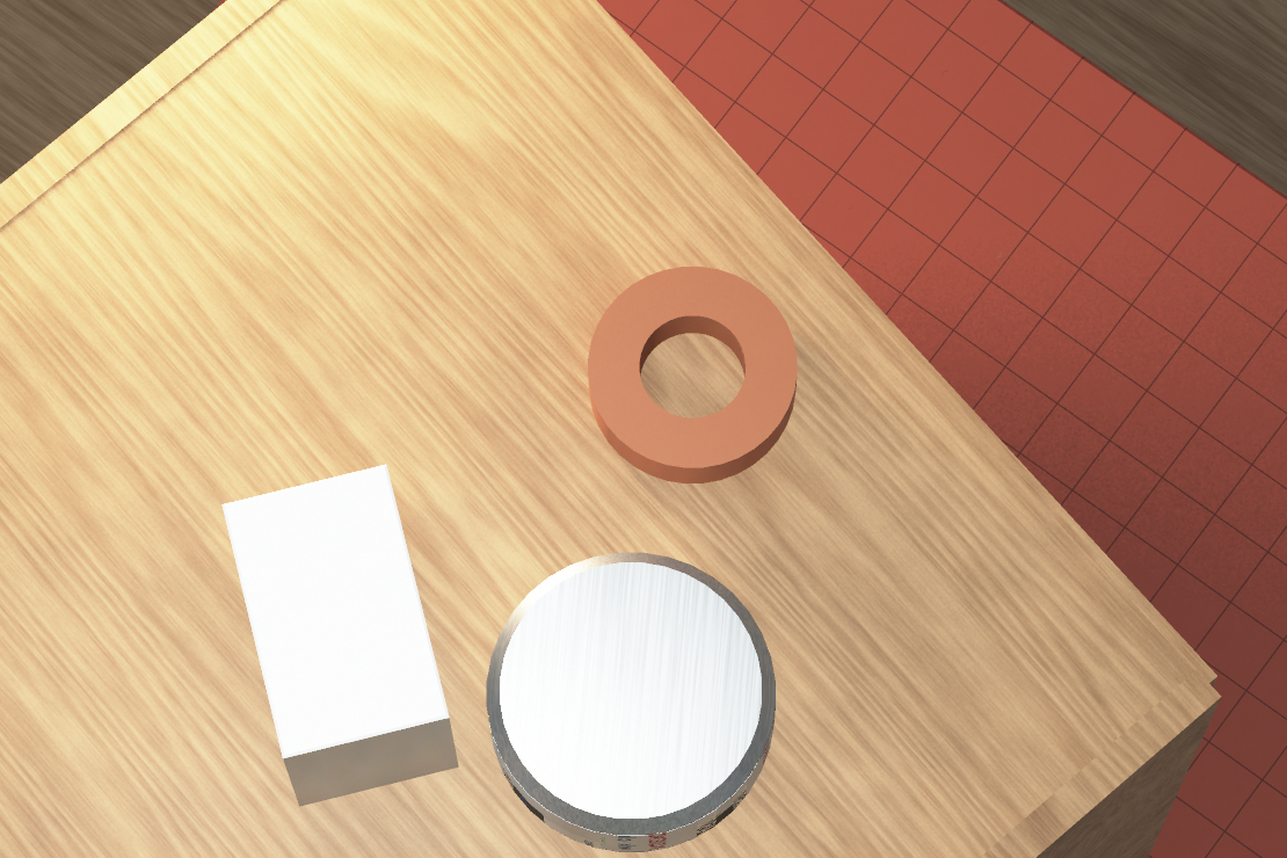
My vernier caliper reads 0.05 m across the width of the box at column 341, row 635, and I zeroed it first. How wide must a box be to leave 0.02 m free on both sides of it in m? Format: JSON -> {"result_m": 0.09}
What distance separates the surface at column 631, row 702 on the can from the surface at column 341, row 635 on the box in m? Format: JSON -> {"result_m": 0.09}
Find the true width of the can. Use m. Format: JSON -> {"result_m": 0.09}
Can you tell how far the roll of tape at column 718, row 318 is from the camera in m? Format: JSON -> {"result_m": 1.69}
